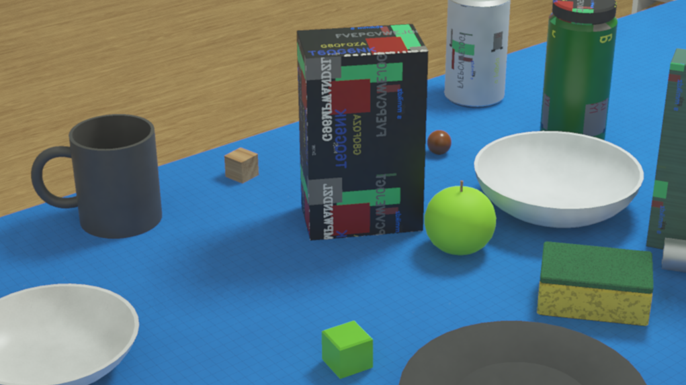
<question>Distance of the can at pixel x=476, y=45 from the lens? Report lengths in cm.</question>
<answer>Approximately 127.5 cm.</answer>
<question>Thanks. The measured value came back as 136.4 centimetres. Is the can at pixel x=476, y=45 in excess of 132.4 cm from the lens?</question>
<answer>Yes.</answer>
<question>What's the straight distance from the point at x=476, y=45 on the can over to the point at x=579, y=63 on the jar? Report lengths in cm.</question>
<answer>It comes to 15.2 cm.</answer>
